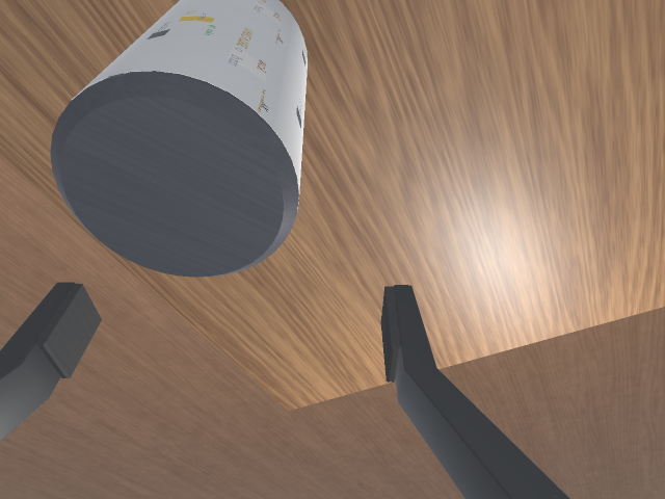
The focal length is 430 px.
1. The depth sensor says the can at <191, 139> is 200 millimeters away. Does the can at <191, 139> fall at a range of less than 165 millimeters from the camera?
nope
